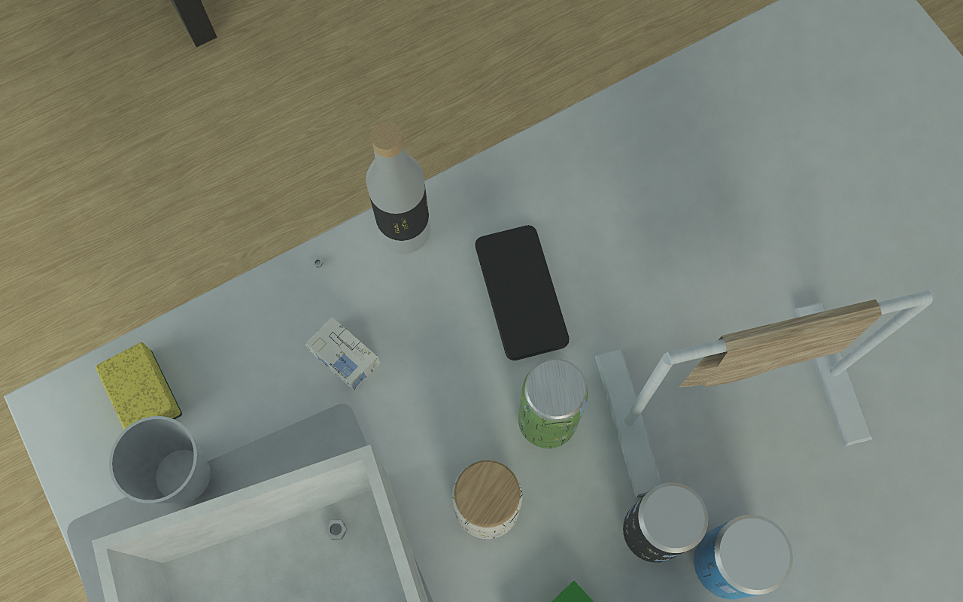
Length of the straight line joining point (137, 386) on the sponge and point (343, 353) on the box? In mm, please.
They're about 222 millimetres apart.
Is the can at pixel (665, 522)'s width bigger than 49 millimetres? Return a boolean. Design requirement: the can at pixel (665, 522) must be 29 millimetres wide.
true
